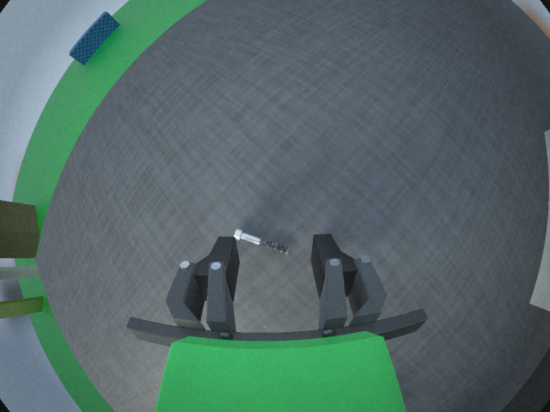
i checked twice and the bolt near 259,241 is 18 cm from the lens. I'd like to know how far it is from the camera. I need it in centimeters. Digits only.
18

